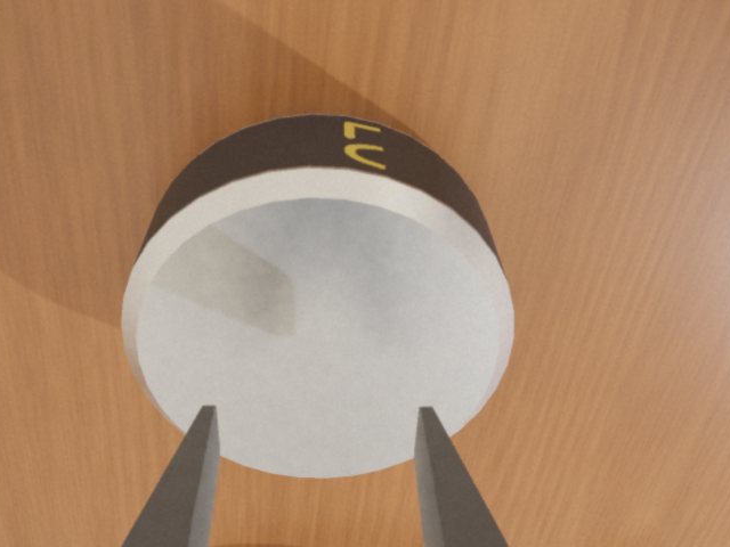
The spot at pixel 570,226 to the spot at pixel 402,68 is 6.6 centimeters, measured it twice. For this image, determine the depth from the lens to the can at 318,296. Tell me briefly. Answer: Depth: 17.1 centimeters.
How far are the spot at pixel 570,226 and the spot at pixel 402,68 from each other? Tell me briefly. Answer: Based on your figure, 6.6 centimeters.
